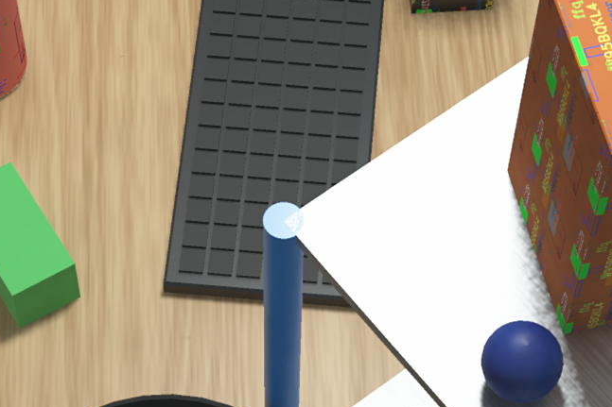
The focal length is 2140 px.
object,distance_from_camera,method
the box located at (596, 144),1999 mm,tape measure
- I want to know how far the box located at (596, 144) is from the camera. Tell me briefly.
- I'll go with the given 1999 mm.
